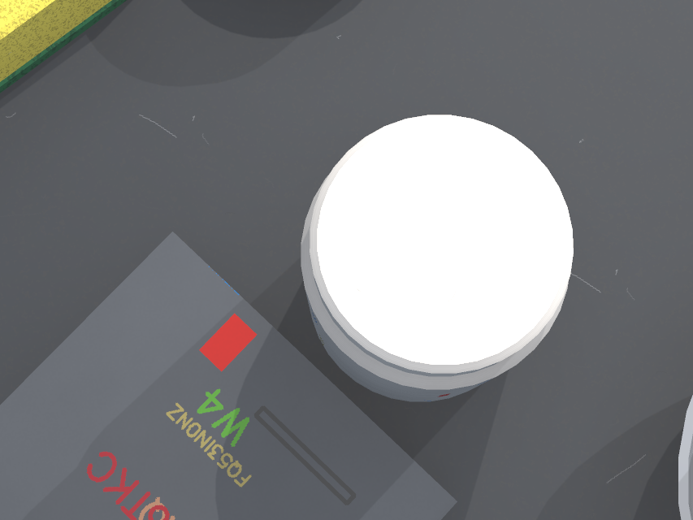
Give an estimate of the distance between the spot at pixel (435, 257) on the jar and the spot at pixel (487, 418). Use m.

0.106 m

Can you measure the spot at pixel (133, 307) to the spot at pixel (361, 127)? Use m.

0.103 m

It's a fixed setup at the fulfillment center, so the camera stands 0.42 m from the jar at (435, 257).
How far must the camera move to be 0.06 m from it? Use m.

0.36 m

